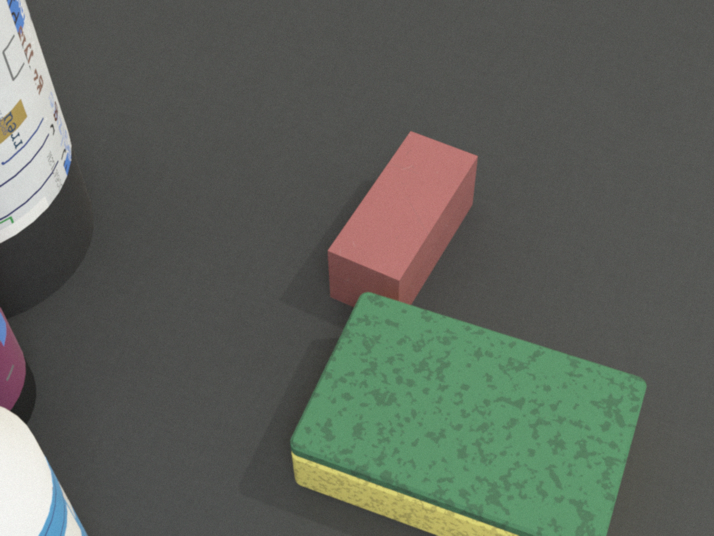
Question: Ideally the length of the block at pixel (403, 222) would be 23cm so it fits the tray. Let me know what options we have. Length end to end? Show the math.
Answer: Depth ≈ 40.3 cm
Opposite edges: (352, 305), (450, 146)
Size in the image = √((450 - 352)² + (305 - 146)²) = 187 px
Focal length ≈ 1070 px
Actual size = depth × size in the image / focal length = 40.3 × 187 / 1070 = 7.0 cm
